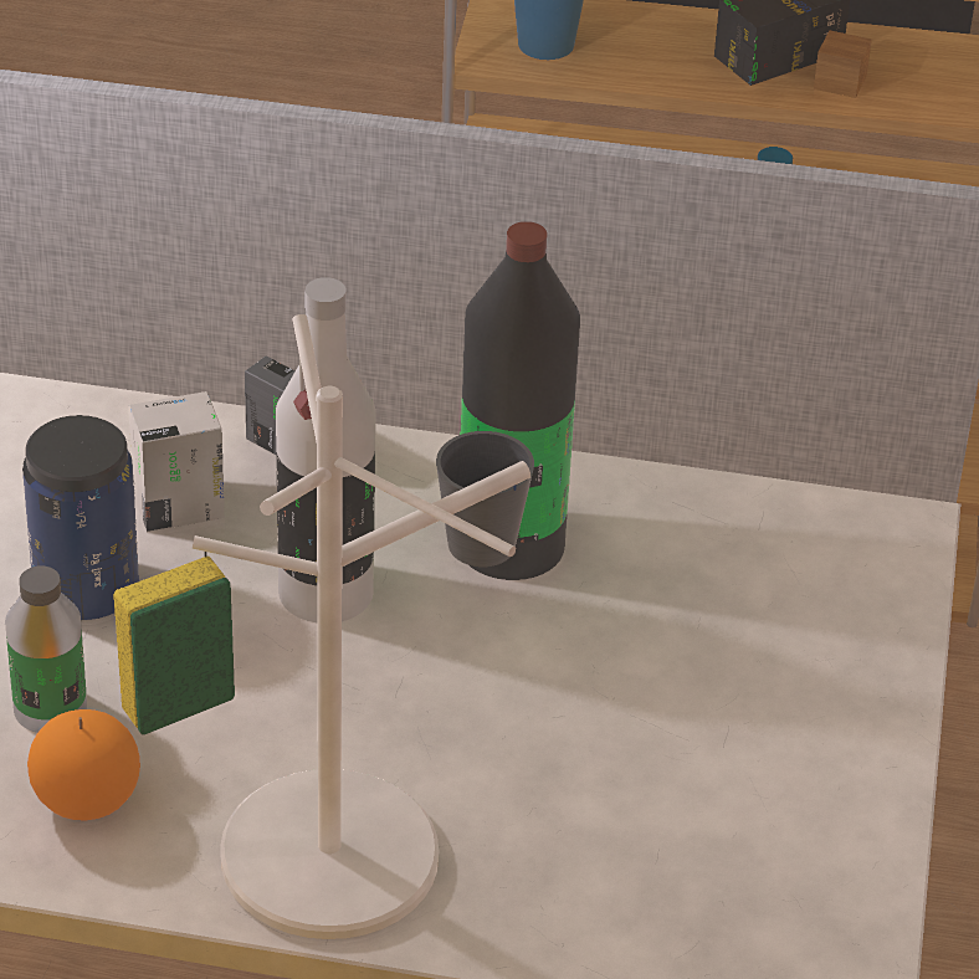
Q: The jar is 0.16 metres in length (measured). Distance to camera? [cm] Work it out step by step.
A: True size ≈ 16.0 cm (given)
Edges: (74, 415), (86, 618)
Apparent size = √((86 - 74)² + (618 - 415)²) = 203 px
Focal length ≈ 3040 px
Depth = focal length × true size / apparent size = 3040 × 16.0 / 203 = 239.6 cm
